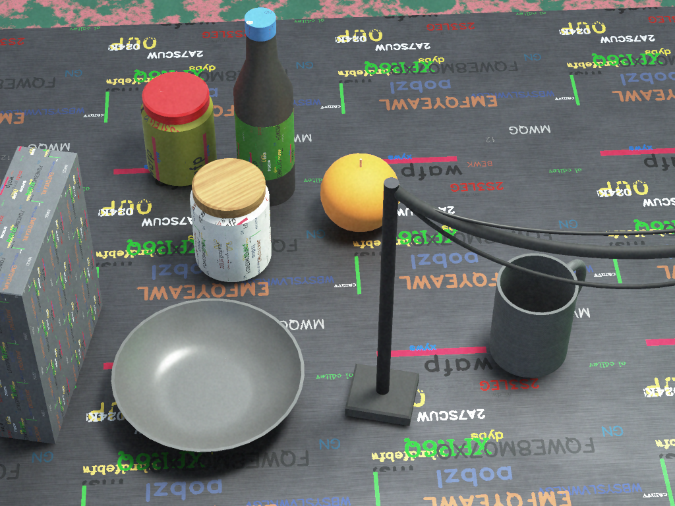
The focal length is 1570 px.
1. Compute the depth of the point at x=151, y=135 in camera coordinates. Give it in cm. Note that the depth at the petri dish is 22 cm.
about 162 cm
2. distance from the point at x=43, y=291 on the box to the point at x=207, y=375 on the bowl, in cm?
about 21 cm
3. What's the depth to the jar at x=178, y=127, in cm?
about 160 cm
